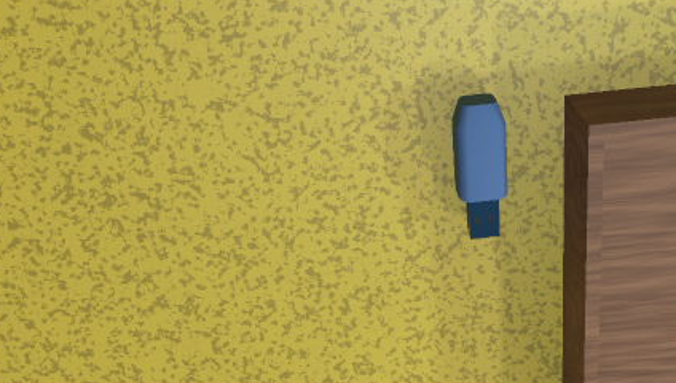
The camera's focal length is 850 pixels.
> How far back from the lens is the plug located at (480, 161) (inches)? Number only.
8.6
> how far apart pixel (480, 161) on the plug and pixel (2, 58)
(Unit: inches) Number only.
4.9
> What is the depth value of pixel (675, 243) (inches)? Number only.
9.5
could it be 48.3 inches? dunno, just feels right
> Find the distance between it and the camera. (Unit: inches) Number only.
9.5
